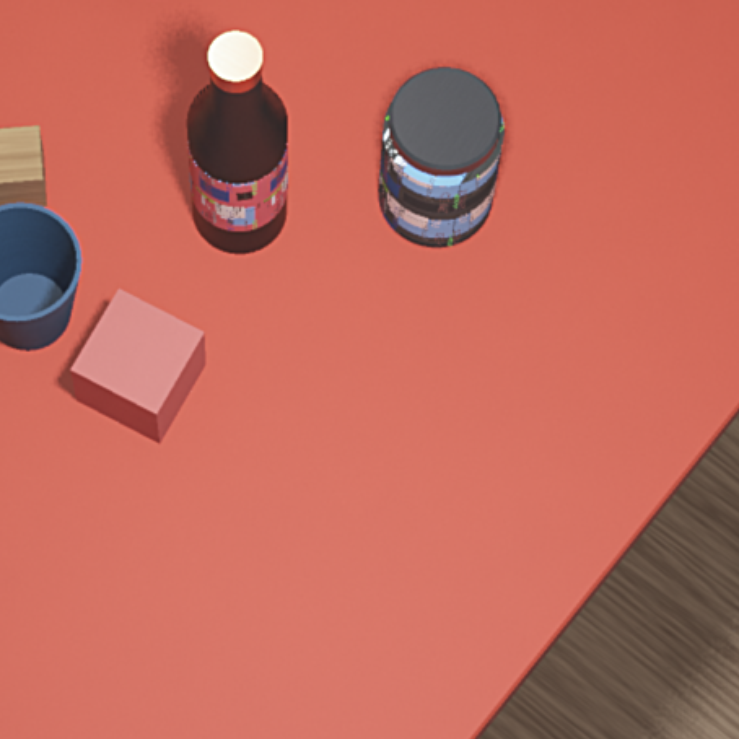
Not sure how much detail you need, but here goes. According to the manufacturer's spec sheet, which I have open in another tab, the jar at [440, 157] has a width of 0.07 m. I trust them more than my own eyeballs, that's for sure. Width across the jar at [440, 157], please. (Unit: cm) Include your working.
Actual size ≈ 7.0 cm (your figure)
No estimate is needed, so the answer is 7.0 cm.
